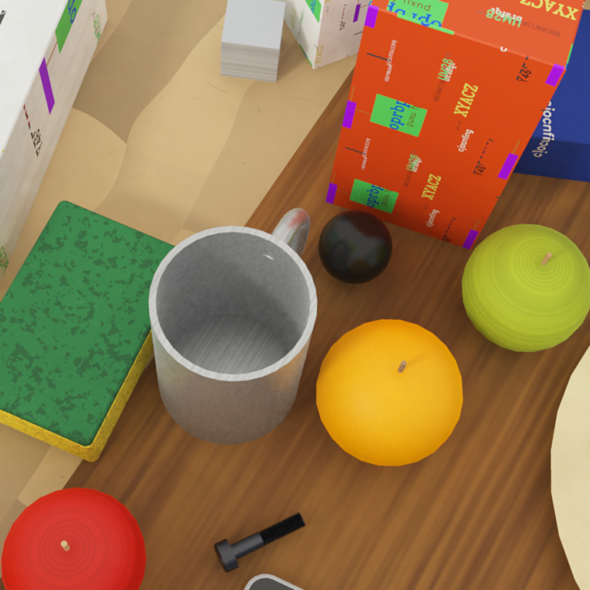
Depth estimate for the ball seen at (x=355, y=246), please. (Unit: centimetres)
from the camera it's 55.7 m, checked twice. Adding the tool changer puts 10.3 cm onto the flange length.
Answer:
I think there's been a mix-up: it looks like 55.7 cm, not 55.7 m.
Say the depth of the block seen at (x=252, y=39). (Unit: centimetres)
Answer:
60.9 cm
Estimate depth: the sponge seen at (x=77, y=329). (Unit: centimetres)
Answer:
52.9 cm
